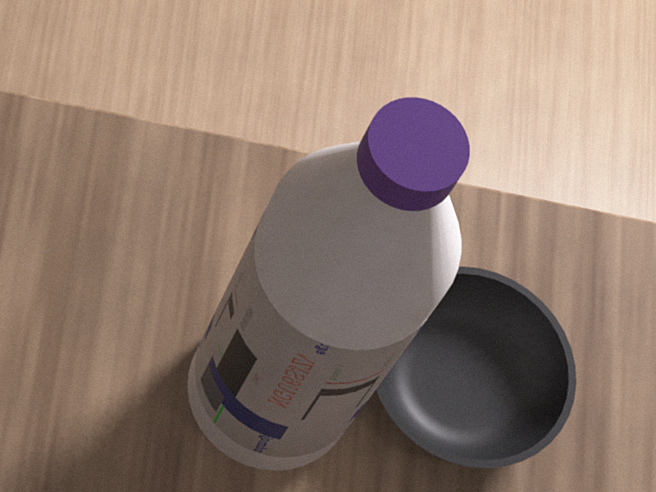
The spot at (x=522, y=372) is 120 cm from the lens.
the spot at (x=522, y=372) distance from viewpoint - 120 cm
